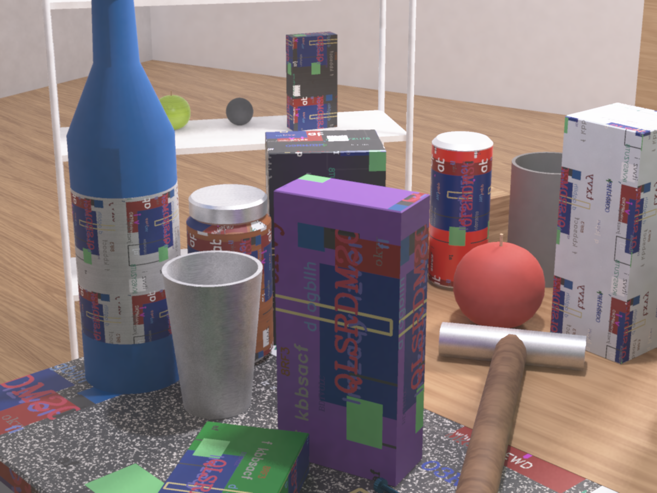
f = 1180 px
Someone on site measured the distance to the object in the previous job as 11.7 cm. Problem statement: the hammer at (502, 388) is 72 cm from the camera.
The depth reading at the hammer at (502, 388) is 72 cm.
